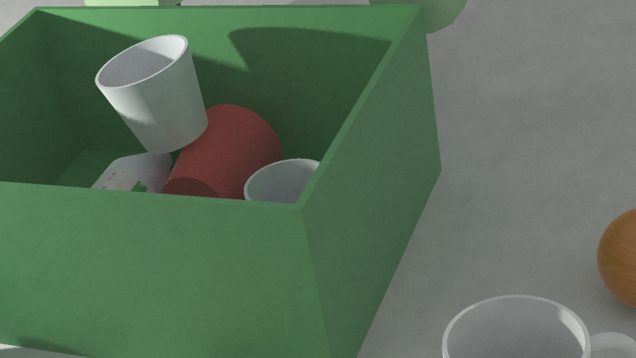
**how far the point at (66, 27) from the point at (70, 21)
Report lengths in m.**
Approximately 0.009 meters

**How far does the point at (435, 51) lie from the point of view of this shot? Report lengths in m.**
Approximately 1.234 meters

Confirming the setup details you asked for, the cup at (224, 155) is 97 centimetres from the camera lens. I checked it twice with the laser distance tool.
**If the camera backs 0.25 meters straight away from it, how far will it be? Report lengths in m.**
1.22 meters

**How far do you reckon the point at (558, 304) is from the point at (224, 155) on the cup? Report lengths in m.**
Approximately 0.36 meters

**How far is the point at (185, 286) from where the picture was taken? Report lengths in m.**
Approximately 0.799 meters

